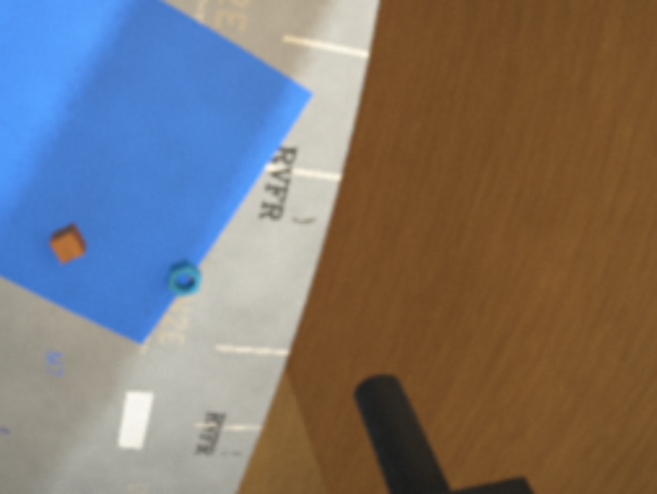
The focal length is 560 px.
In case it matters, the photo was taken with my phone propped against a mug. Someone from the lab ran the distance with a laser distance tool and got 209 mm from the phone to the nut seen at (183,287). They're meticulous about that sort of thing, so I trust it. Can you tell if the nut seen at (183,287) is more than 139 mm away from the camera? Yes.
